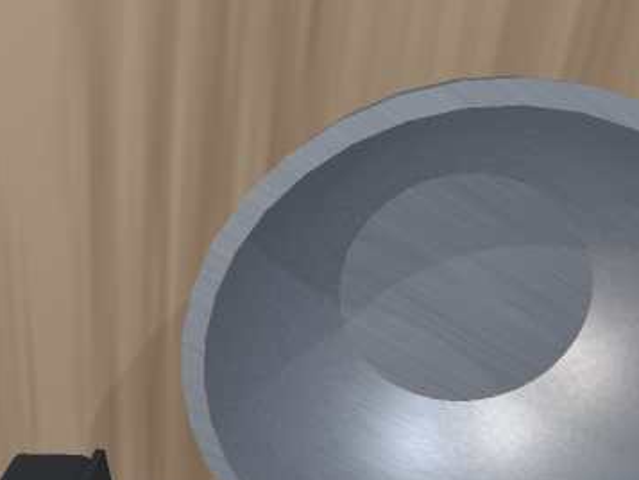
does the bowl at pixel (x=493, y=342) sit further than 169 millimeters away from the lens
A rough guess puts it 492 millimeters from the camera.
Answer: no
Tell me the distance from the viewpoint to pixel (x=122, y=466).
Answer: 153 millimeters
